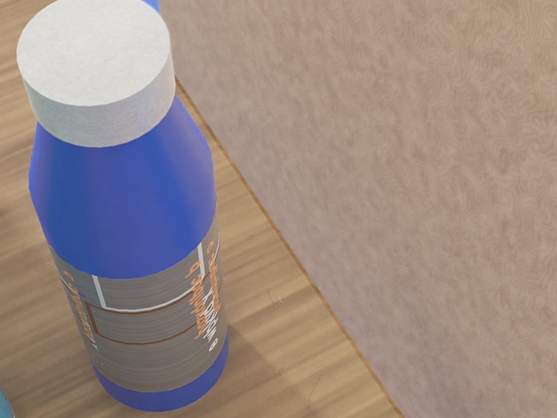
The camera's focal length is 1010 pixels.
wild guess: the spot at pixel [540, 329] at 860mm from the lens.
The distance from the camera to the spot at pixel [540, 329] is 723mm.
